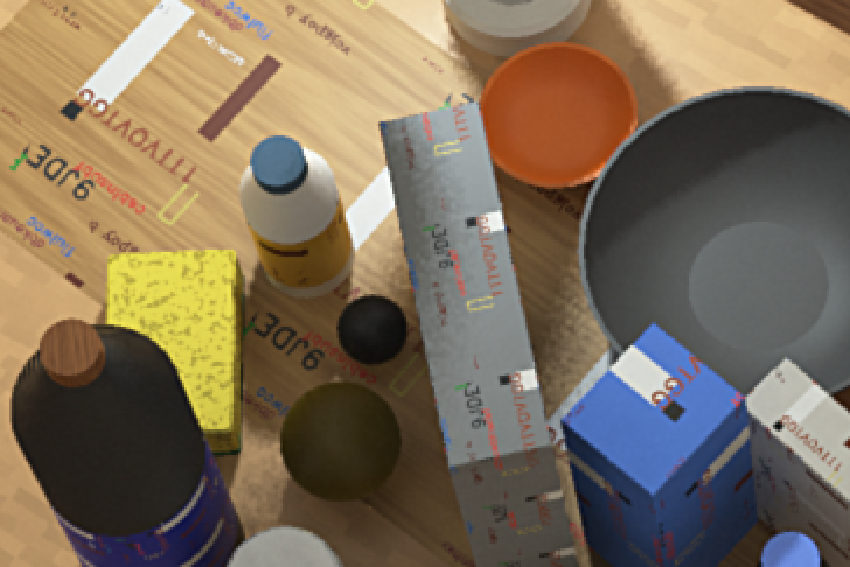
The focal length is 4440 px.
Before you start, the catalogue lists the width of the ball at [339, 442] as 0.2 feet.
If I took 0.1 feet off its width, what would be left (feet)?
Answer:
0.1
